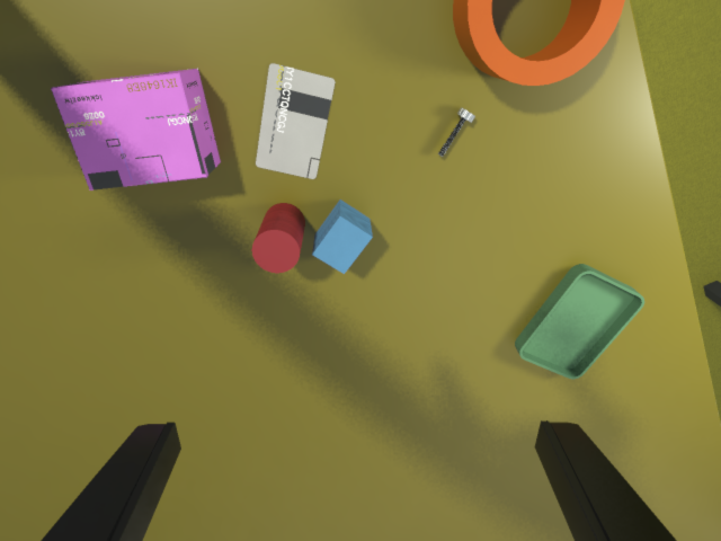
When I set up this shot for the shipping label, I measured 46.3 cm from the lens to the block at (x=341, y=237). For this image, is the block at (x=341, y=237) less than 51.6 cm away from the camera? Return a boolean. true
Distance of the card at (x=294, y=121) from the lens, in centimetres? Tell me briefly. The camera is 46 cm from the card at (x=294, y=121).
